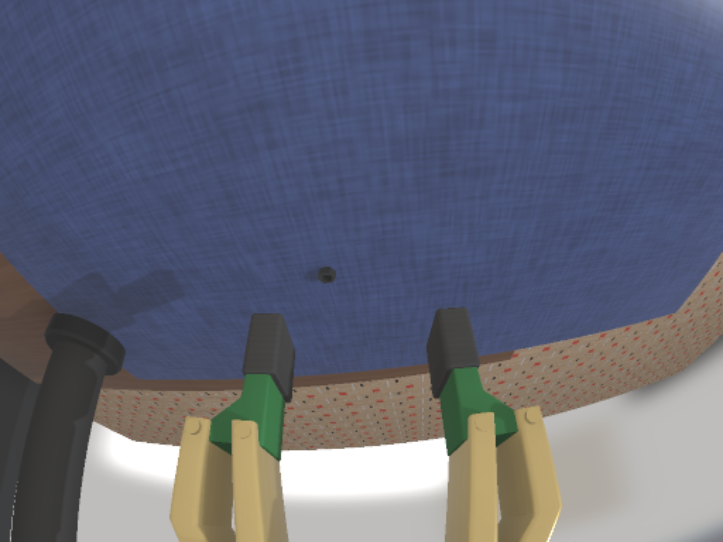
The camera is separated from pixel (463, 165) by 16.1 cm.
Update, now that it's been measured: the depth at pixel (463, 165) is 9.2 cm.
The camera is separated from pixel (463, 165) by 9.2 cm.
